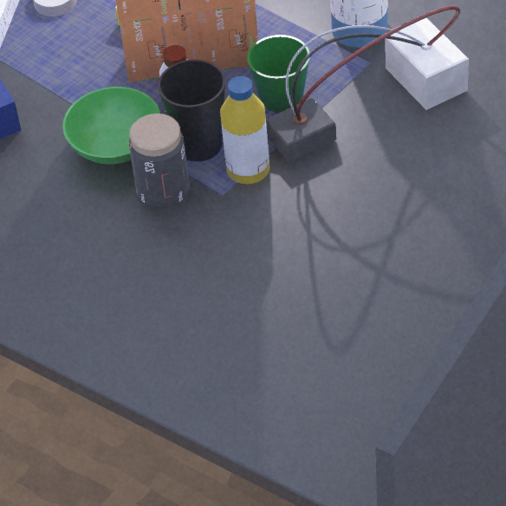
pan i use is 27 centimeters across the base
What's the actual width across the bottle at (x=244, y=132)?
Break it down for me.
Distance ≈ 217.0 cm
Endpoints: (223, 132), (266, 127)
Span in pixels = √((266 − 223)² + (132 − 127)²) = 43 px
Focal length ≈ 1750 px
True span = distance × span in pixels ÷ focal length = 217.0 × 43 ÷ 1750 = 5.3 cm
